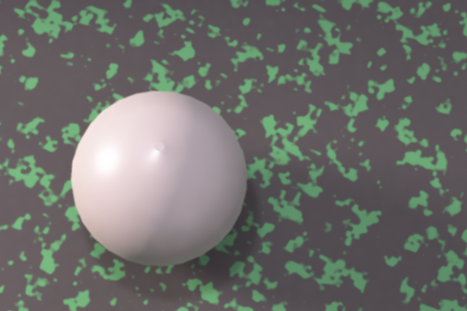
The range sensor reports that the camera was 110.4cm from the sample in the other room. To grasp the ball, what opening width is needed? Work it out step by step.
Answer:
Depth ≈ 46.0 cm
Endpoints: (81, 217), (236, 139)
Span in pixels = sqrt((236 - 81)^2 + (217 - 139)^2) = 174 px
Focal length ≈ 1150 px
Actual span = depth * span in pixels / focal length = 46.0 * 174 / 1150 = 7.0 cm
